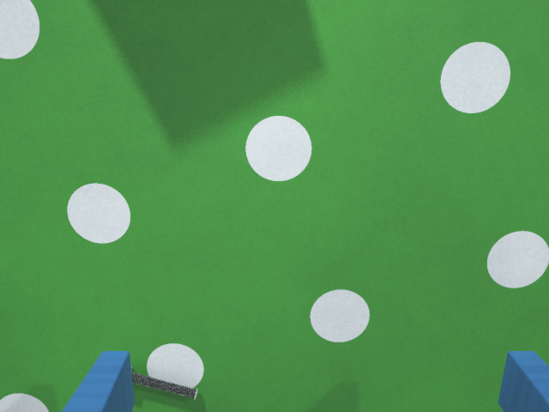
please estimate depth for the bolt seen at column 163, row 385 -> 0.127 metres
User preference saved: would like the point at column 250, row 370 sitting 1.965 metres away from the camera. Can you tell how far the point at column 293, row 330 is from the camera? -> 0.126 metres
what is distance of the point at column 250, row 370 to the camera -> 0.13 metres
